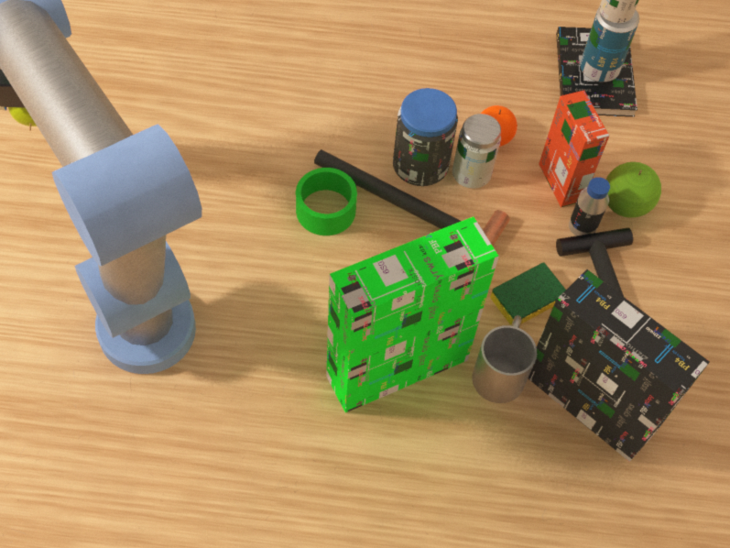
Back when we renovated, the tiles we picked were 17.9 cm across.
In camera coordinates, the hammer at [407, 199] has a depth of 160.7 cm.
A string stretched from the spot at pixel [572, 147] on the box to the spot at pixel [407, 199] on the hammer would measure 25.4 cm.
